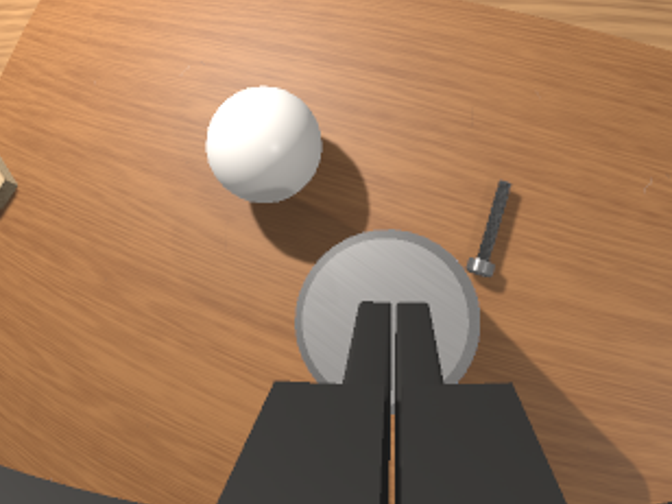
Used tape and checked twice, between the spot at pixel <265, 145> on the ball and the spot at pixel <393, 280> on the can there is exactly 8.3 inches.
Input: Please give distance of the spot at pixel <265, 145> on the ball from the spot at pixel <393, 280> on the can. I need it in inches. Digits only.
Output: 8.3
